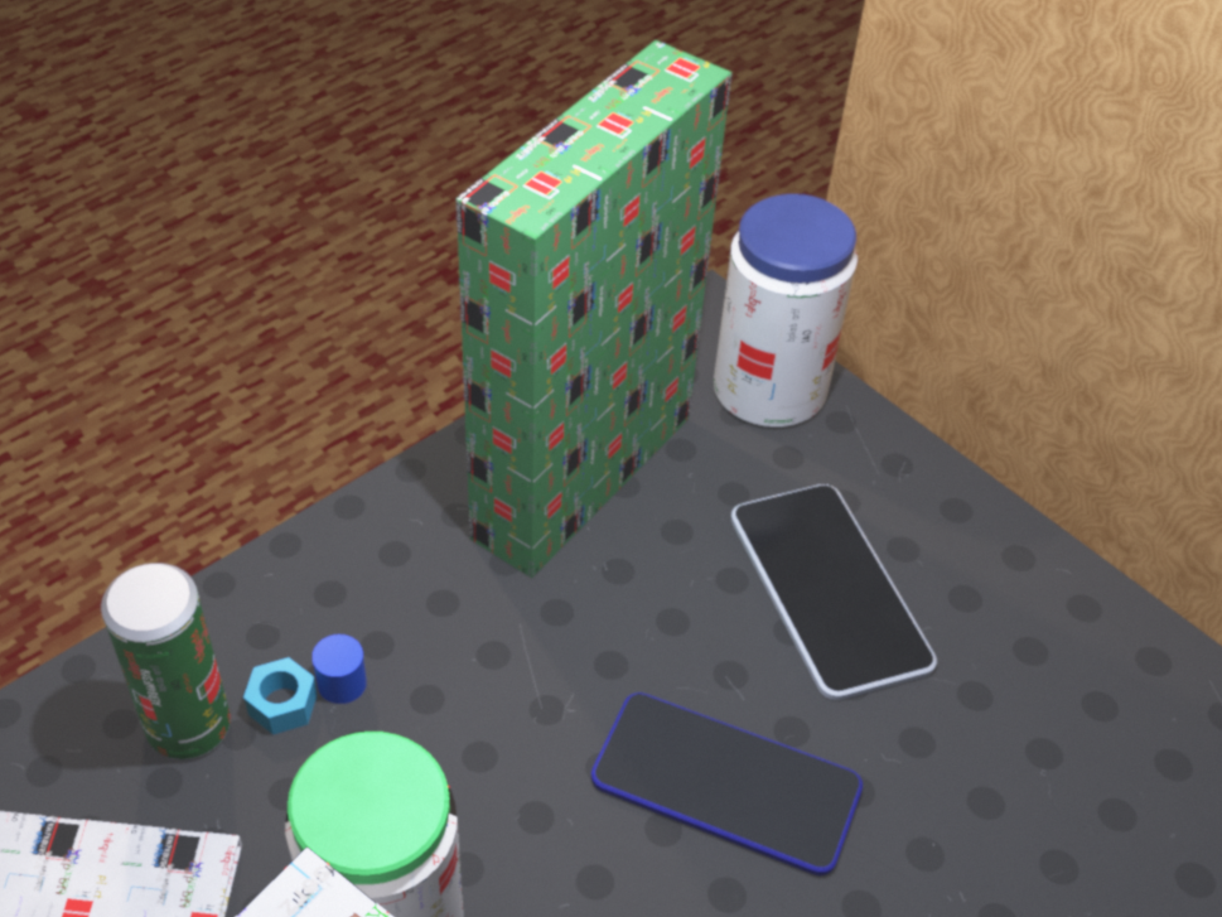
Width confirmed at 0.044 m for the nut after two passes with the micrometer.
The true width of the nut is 0.044 m.
